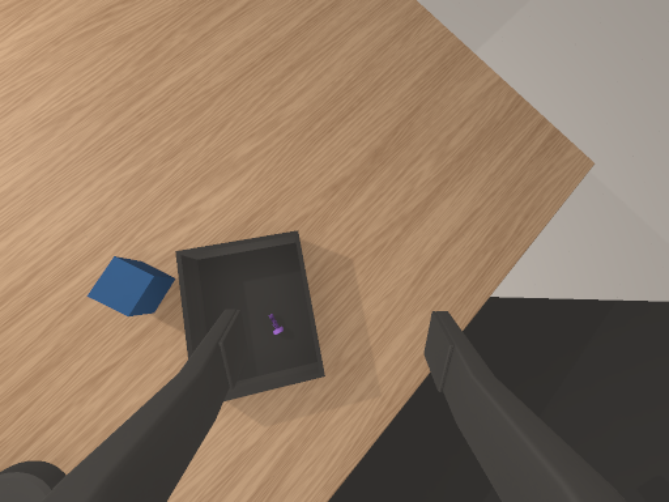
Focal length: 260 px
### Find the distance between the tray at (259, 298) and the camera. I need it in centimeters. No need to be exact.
30 cm

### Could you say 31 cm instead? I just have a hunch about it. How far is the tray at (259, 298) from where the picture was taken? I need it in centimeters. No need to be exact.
30 cm

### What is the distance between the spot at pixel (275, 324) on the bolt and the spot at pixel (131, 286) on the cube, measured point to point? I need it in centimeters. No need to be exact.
15 cm

